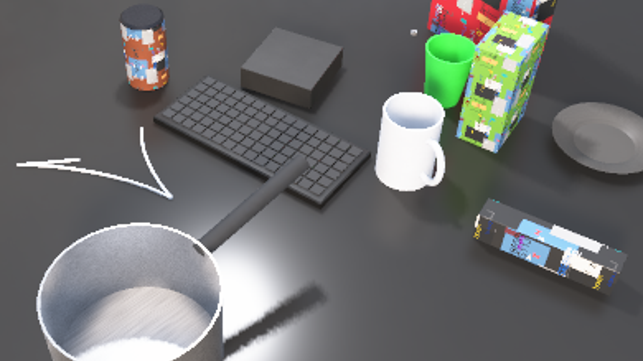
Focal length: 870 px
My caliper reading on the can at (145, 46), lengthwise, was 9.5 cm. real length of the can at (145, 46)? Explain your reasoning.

True size = 9.5 cm (from the question)
No estimate is needed, so the answer is 9.5 cm.
